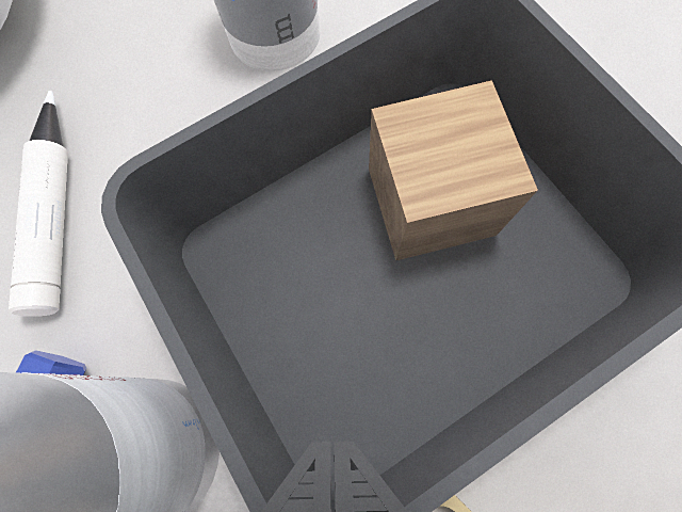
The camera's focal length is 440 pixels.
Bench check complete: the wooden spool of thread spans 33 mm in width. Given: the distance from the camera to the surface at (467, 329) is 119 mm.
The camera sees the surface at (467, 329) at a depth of 119 mm.
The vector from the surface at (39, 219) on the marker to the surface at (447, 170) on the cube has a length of 113 mm.
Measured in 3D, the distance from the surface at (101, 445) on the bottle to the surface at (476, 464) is 61 mm.
